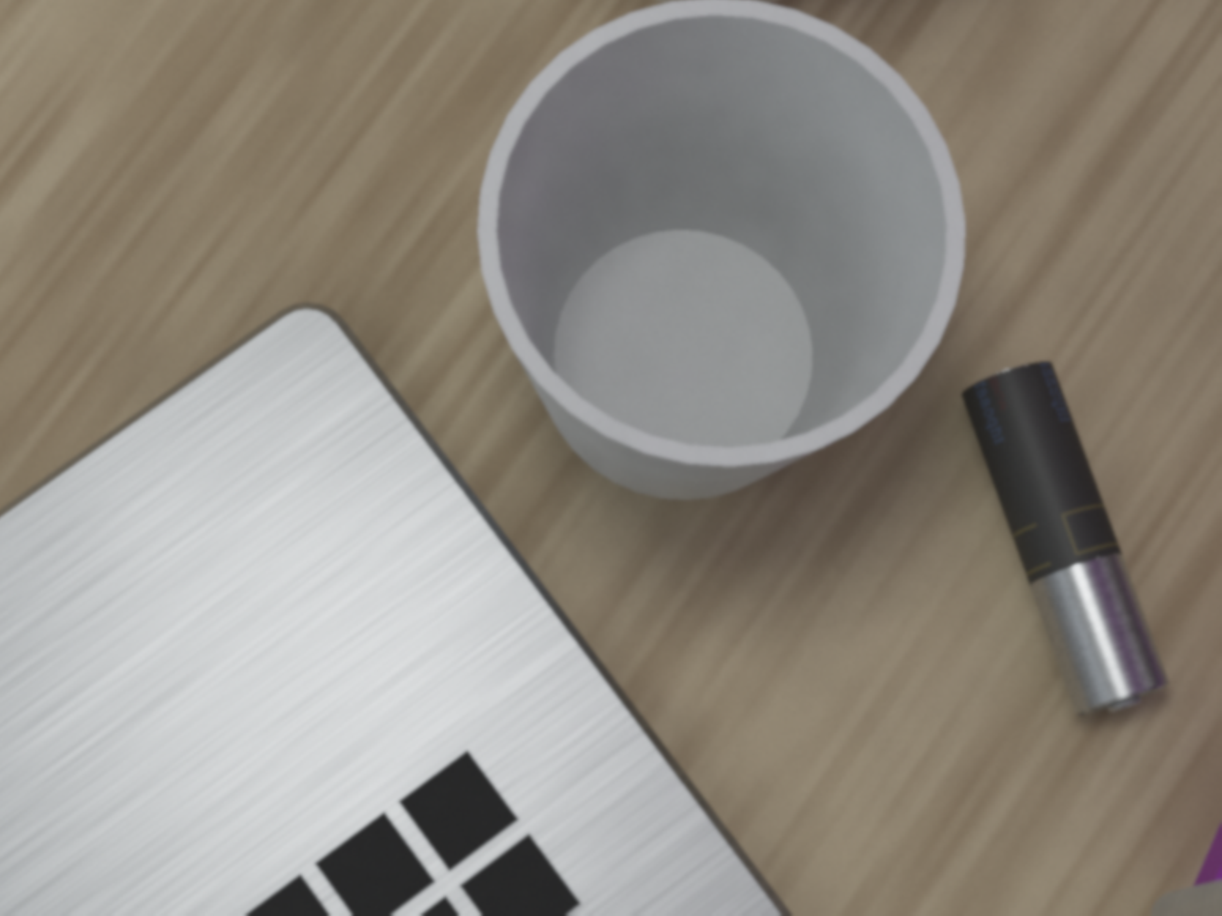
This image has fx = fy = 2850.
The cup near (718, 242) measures 80 mm across.
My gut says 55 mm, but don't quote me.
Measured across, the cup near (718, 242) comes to 80 mm.
